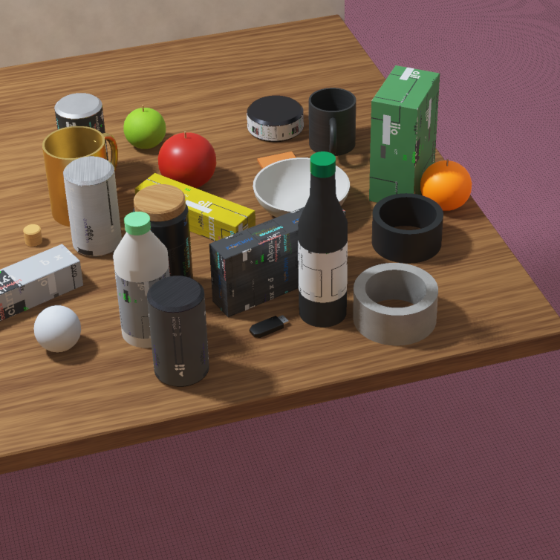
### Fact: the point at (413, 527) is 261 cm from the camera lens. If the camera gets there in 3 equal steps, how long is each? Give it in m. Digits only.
0.87

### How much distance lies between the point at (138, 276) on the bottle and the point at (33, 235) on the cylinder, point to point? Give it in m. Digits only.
0.28

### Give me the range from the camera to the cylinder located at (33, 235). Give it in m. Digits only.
1.87

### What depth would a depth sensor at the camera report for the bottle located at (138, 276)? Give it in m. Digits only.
1.65

